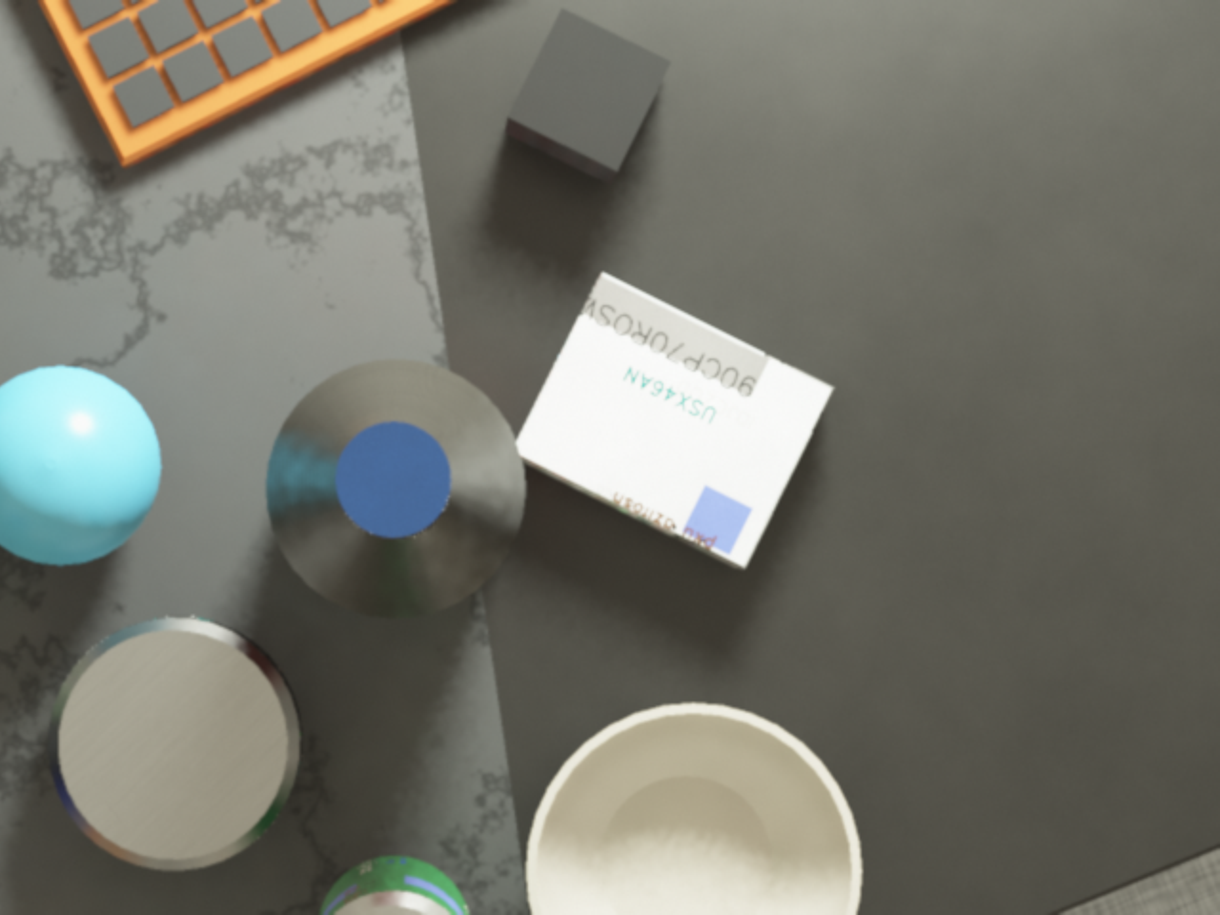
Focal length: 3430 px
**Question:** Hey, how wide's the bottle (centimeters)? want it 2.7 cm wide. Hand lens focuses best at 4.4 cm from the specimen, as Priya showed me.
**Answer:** ~7.5 cm

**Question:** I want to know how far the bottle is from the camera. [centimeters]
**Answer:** ~88.8 cm

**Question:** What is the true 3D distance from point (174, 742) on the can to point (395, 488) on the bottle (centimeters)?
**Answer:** ~28.8 cm

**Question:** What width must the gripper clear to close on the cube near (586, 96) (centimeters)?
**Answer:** ~4 cm

